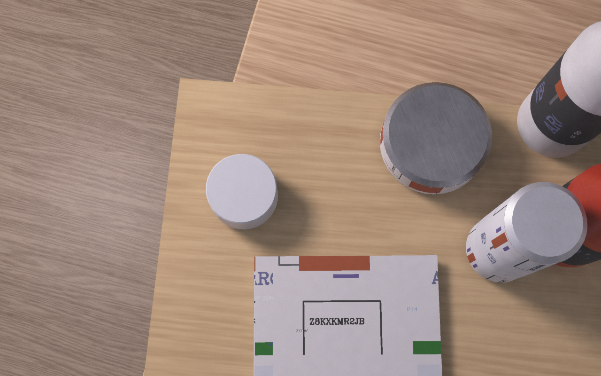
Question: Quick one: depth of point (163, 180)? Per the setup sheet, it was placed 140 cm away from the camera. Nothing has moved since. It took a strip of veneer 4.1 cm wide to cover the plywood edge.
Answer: 140 cm

